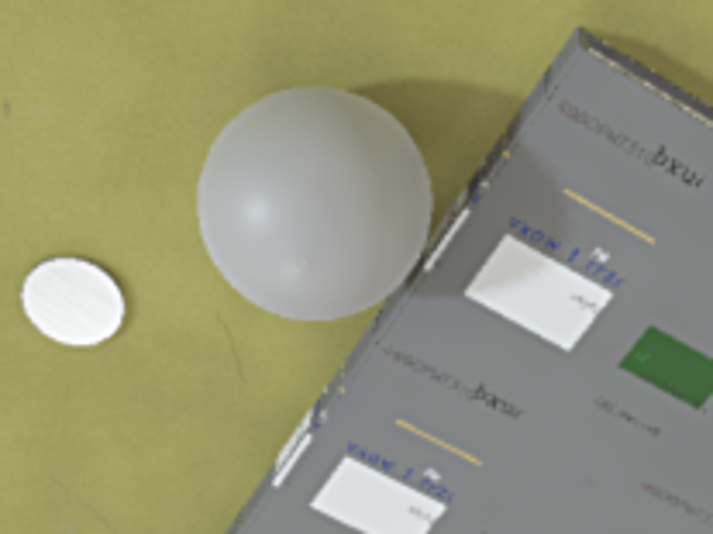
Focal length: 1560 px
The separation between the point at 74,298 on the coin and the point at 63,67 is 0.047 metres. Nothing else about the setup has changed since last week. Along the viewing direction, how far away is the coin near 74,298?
0.305 metres
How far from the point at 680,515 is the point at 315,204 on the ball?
0.11 metres
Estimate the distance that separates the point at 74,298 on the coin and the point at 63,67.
0.047 metres
